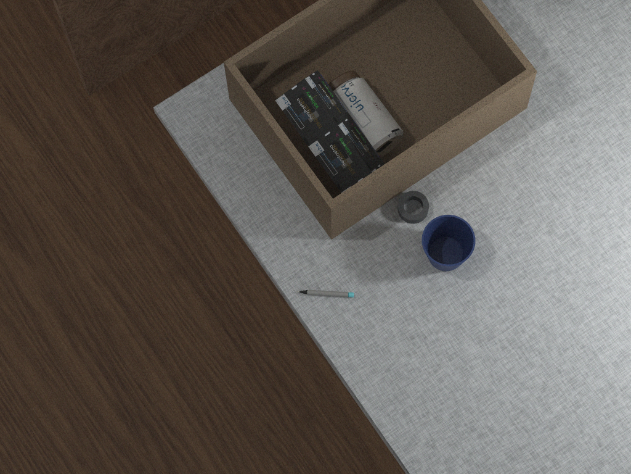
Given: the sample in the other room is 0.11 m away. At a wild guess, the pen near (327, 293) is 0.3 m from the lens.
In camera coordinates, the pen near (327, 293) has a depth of 3.1 m.
